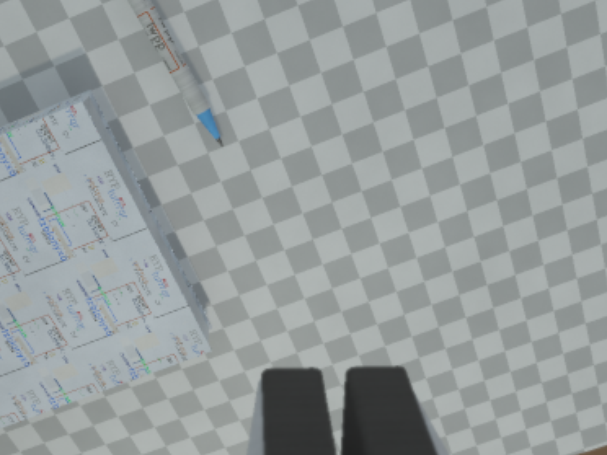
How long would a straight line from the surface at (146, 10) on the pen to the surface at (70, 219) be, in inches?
4.7 inches
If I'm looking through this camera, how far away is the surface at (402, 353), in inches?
17 inches
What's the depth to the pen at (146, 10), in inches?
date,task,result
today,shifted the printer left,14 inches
12.1 inches
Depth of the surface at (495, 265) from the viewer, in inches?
16.1 inches
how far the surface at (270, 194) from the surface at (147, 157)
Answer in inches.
3 inches
